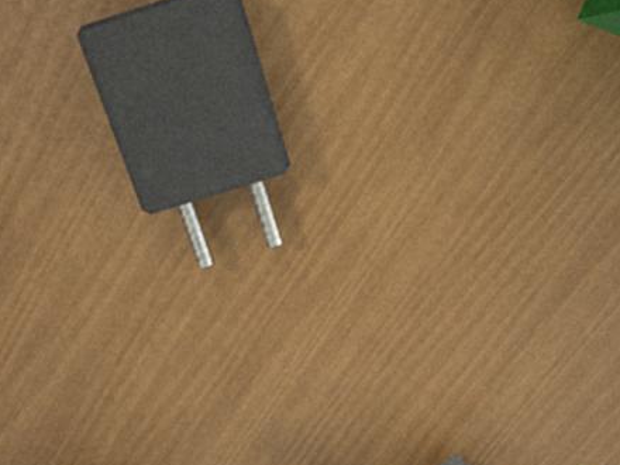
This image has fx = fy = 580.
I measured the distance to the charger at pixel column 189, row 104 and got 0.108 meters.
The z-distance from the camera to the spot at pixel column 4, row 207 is 0.123 meters.
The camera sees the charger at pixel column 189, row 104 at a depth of 0.108 meters.
